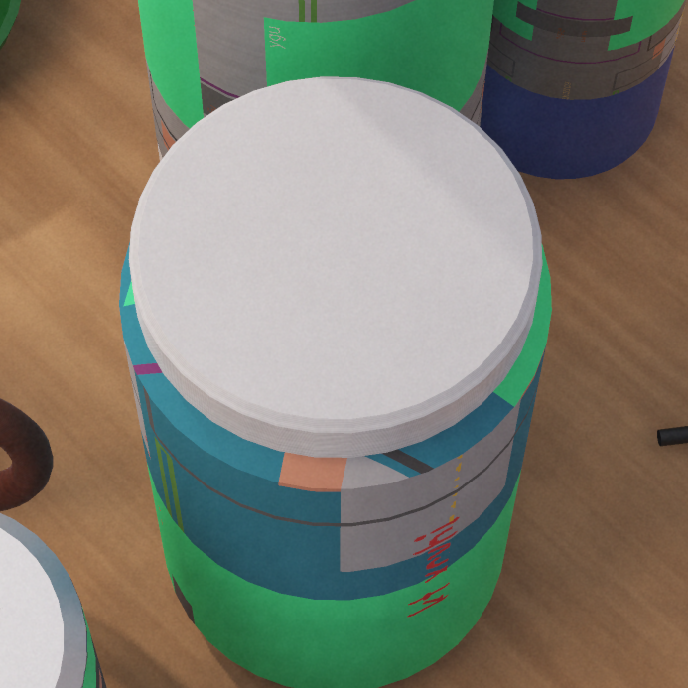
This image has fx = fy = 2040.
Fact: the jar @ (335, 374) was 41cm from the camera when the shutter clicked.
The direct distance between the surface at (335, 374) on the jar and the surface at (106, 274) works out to 20.8cm.
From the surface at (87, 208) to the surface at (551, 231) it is 14cm.
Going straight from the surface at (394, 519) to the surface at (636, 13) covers 18.2cm.
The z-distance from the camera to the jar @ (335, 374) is 41cm.
